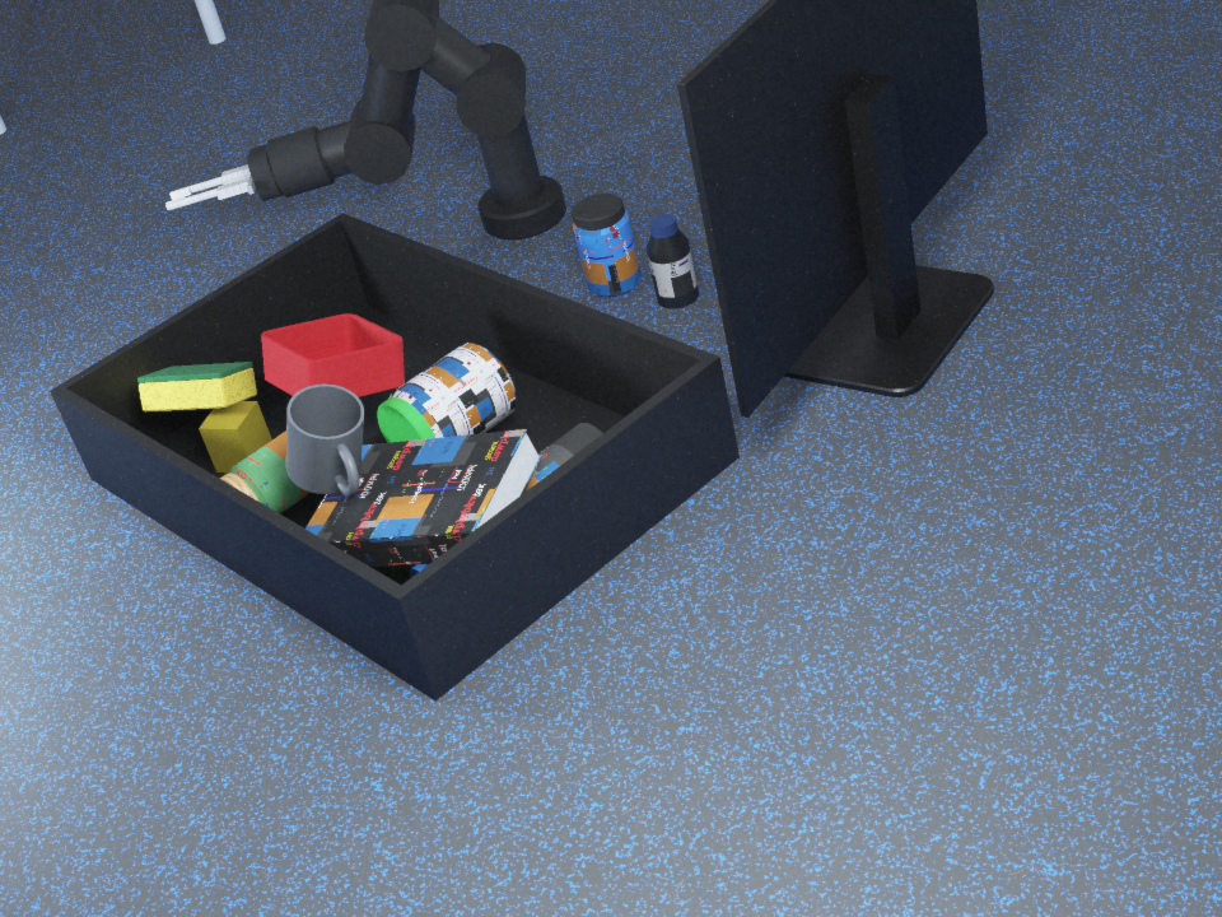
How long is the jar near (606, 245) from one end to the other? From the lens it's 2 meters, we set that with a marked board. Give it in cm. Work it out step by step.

Depth ≈ 200.0 cm (your figure)
Endpoints: (594, 195), (618, 296)
Apparent size = √((618 − 594)² + (296 − 195)²) = 104 px
Focal length ≈ 1800 px
True size = depth × apparent size / focal length = 200.0 × 104 / 1800 = 11.6 cm
